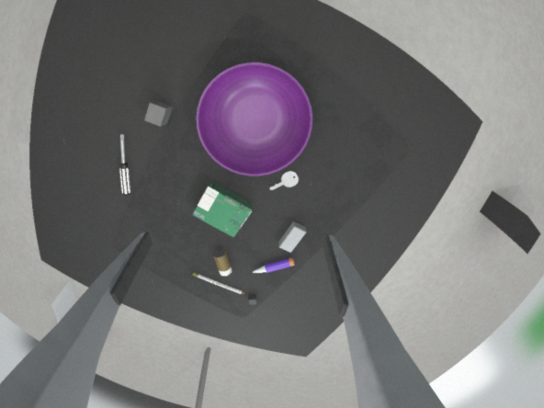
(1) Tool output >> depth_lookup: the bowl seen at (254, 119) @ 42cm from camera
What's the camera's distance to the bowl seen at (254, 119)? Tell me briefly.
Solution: 42cm from the camera.
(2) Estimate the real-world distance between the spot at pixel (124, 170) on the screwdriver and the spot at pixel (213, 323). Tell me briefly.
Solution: I get 50.5cm.
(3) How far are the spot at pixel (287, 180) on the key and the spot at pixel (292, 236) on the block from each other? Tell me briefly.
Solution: Straight line: 11.9cm.
